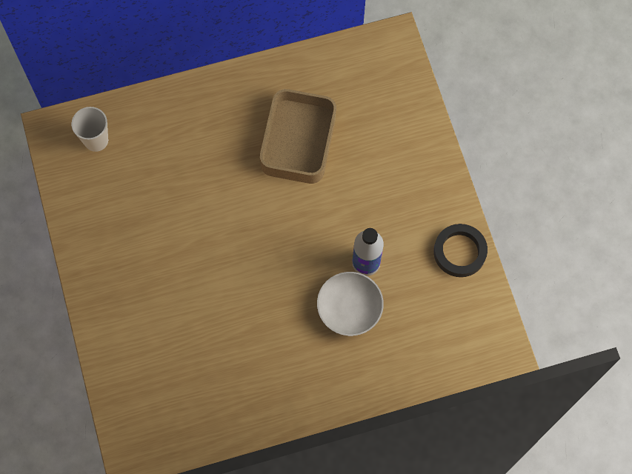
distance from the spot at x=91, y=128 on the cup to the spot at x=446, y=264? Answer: Approx. 0.81 m.
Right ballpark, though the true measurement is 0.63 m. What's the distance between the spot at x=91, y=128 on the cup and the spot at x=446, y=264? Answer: 0.63 m.
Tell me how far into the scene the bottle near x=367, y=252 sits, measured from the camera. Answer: Approx. 1.94 m.
